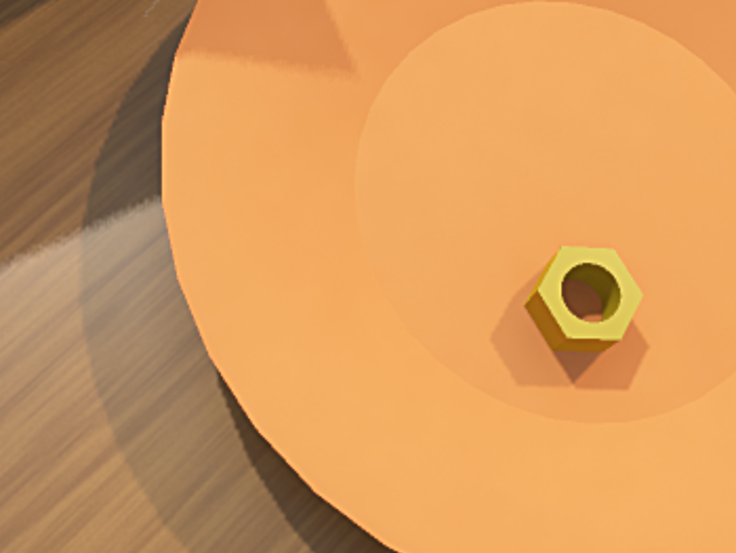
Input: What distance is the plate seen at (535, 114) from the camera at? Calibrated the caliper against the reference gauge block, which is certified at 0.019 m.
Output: It's 0.218 m away.
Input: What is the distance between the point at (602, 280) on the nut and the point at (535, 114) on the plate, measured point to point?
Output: Around 0.042 m.
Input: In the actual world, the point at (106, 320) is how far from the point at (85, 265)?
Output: They're about 0.012 m apart.
